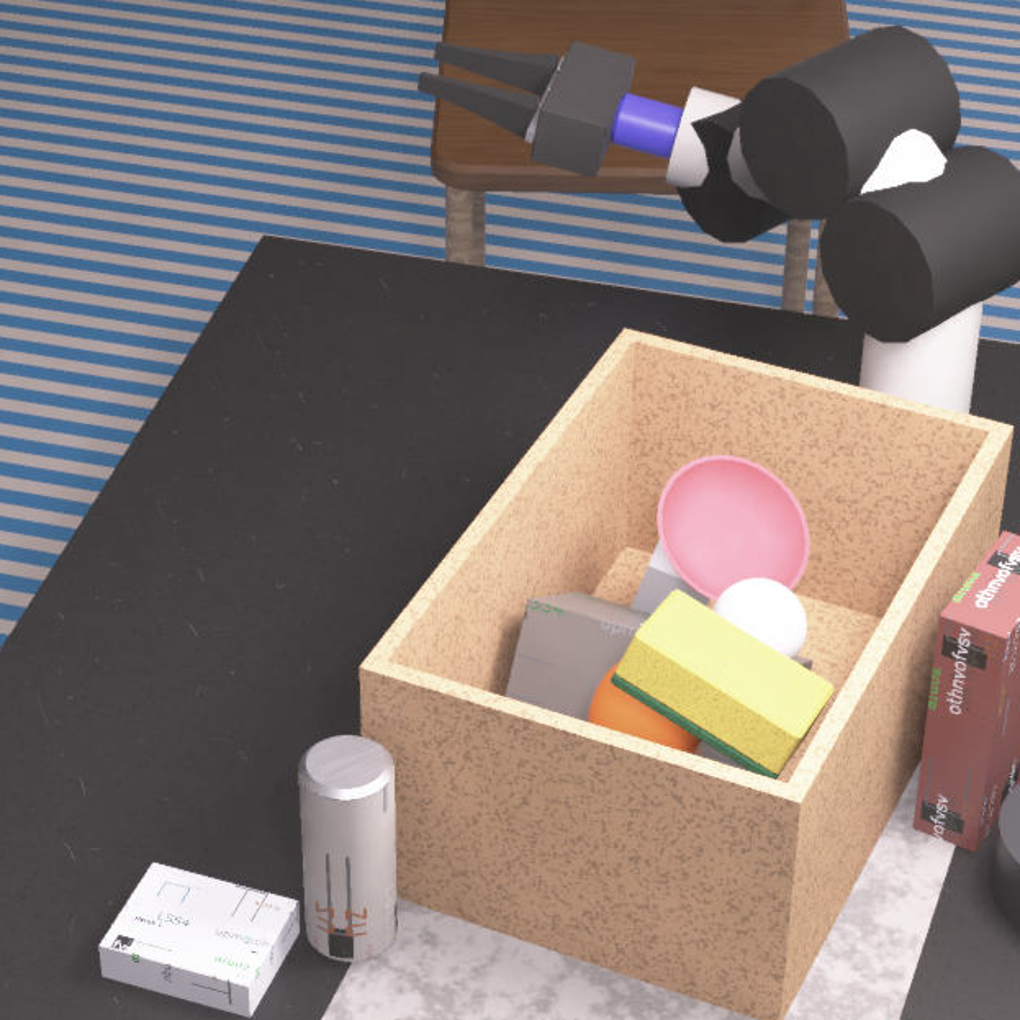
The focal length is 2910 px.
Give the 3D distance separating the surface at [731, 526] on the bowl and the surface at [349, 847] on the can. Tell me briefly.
roughly 0.36 m
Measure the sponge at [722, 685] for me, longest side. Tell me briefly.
0.11 m or so.
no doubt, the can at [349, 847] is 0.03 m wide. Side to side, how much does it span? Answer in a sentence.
No need to estimate: it's 0.03 m.
